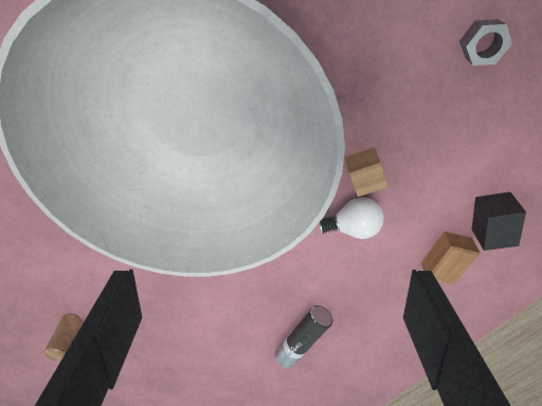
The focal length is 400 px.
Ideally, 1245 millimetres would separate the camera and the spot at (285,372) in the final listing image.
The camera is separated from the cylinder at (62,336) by 334 millimetres.
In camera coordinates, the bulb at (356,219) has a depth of 249 millimetres.
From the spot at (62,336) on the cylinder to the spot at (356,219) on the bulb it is 265 millimetres.
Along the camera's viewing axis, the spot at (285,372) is 405 millimetres out.
